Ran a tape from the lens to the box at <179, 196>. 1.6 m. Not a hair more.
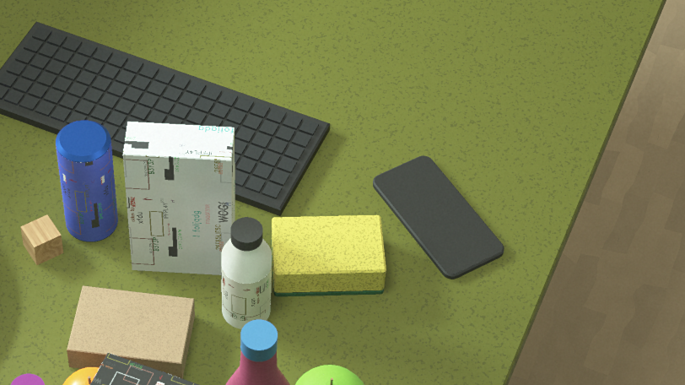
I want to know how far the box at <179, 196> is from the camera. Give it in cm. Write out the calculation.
Depth ≈ 160.0 cm (as stated)
No estimate is needed, so the answer is 160.0 cm.
